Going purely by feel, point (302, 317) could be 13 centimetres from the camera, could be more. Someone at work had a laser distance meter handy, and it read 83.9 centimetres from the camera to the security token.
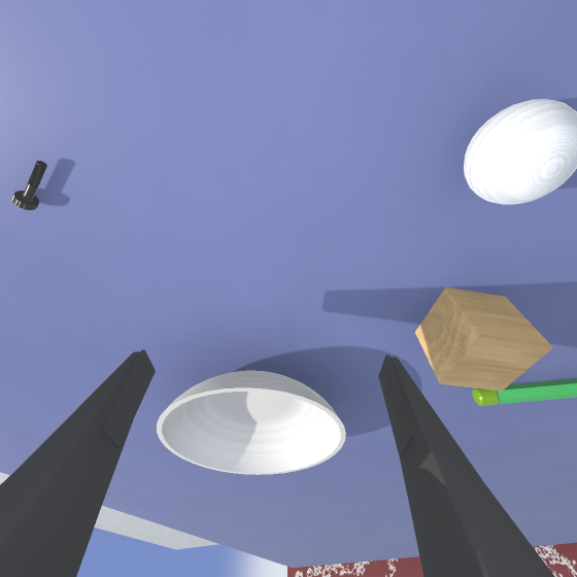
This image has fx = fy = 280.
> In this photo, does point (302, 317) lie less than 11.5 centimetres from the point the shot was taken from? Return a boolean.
False
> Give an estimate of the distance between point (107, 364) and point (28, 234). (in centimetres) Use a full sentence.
As the crow flies, point (107, 364) to point (28, 234) is 8.8 centimetres.
